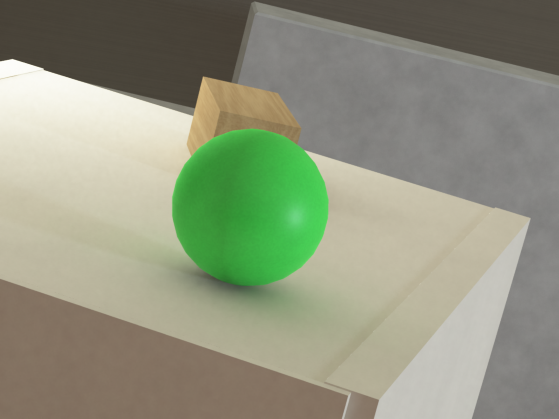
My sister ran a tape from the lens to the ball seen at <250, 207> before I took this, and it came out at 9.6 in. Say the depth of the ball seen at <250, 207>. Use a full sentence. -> The range from the camera to the ball seen at <250, 207> is 9.6 in.
